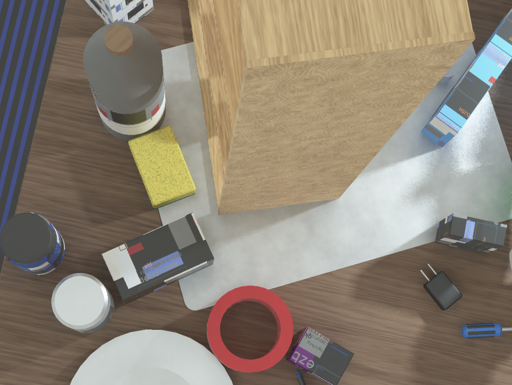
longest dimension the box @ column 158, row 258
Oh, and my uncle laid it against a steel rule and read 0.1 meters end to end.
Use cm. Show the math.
Real span = 10.0 cm (given)
So the length is 10.0 cm.
